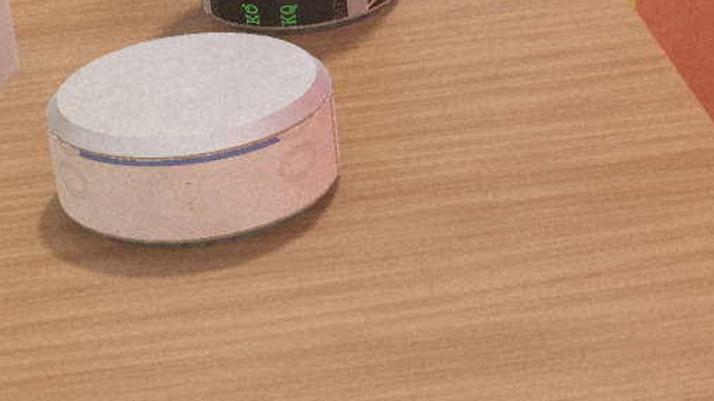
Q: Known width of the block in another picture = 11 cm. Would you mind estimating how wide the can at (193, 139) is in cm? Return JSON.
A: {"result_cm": 8.3}
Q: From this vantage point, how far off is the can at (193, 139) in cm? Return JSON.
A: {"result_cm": 53.2}
